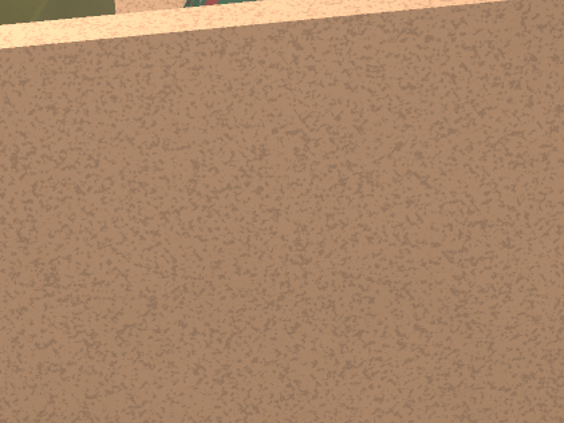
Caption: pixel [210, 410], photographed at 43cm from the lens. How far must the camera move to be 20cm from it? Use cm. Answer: 23
